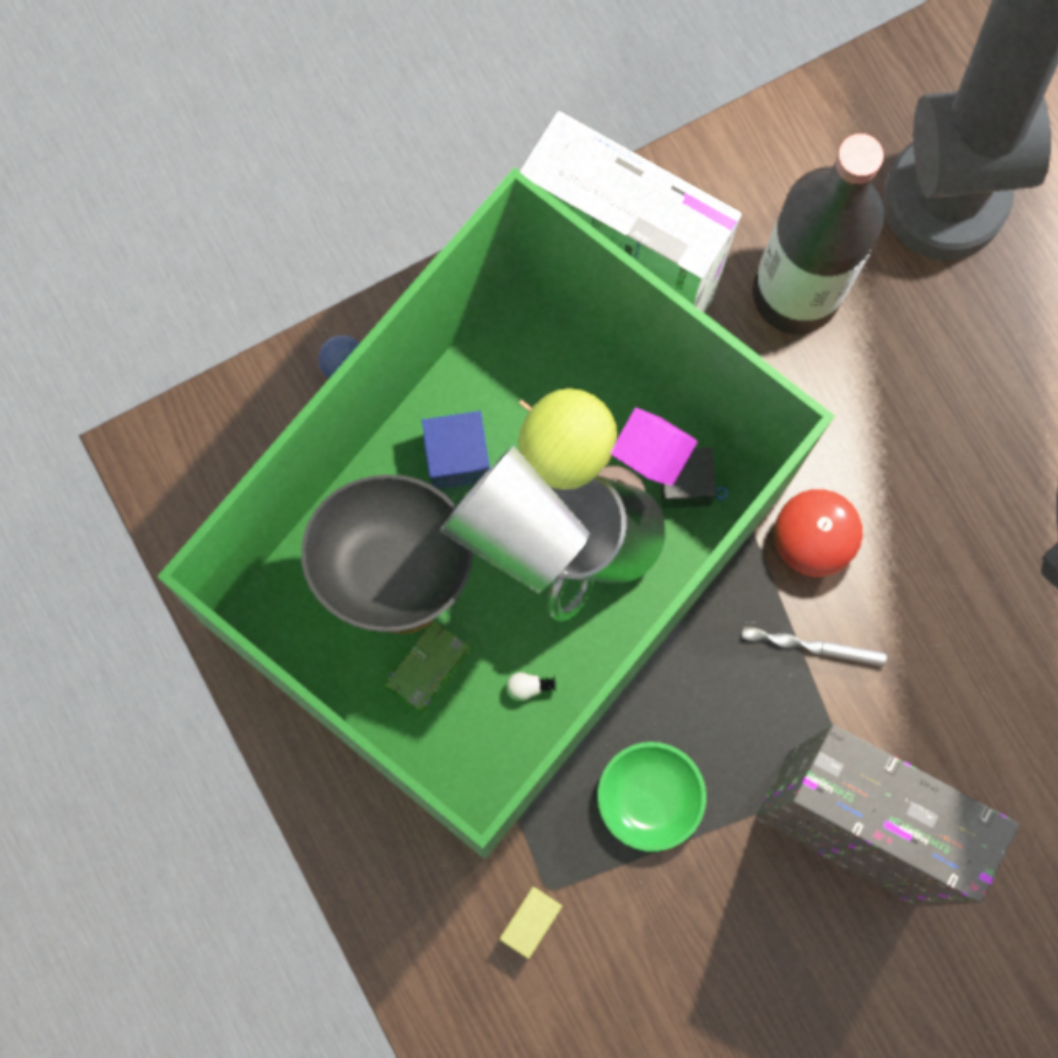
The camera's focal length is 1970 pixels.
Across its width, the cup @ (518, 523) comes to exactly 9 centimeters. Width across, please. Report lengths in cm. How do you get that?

Actual size = 9.0 cm, as given
Answer: 9.0 cm
